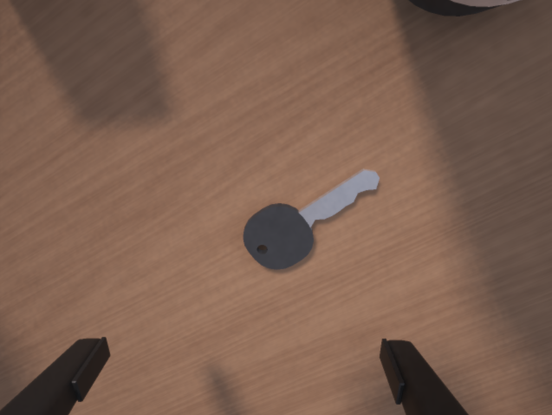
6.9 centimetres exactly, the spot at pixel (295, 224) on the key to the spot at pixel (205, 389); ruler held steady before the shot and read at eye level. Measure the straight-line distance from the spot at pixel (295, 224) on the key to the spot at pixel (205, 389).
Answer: 6.9 centimetres
